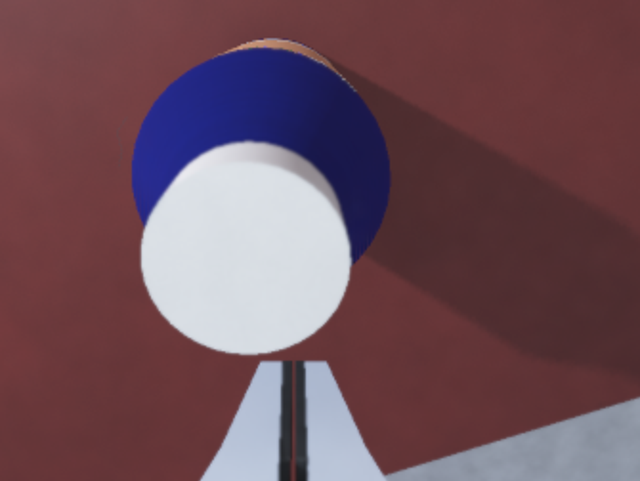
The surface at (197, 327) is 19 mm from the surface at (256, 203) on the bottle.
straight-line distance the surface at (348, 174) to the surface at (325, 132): 8 mm
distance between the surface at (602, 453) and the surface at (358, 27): 1136 mm
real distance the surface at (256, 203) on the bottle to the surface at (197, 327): 19 mm
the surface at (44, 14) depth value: 166 mm
